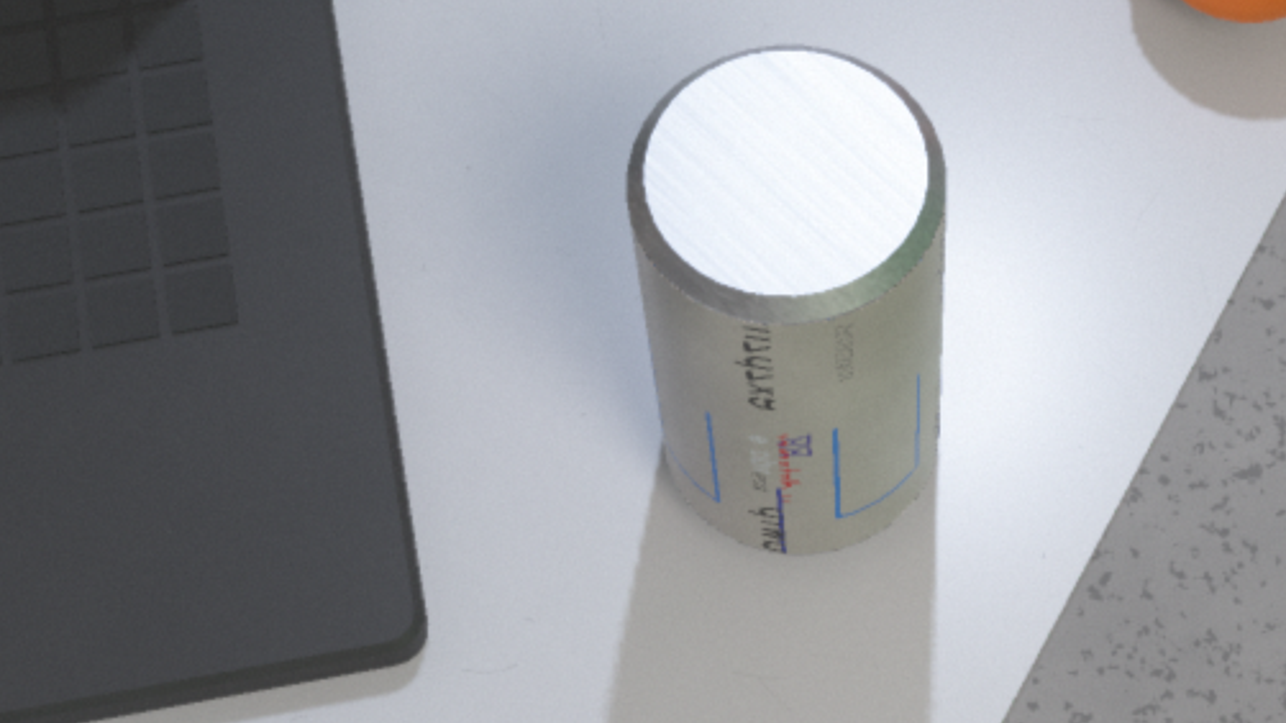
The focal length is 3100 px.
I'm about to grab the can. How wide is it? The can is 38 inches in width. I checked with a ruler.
It looks closer to 2.5 inches, so I'd double-check that 38 inches.
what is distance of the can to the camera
24.5 inches
